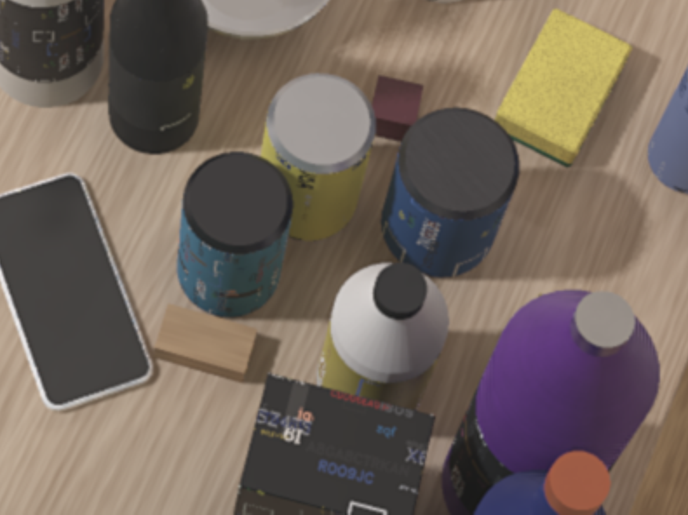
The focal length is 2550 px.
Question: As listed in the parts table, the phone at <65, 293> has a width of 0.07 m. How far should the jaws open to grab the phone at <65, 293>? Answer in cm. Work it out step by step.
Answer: Actual span = 7.0 cm (given)
So the width is 7.0 cm.
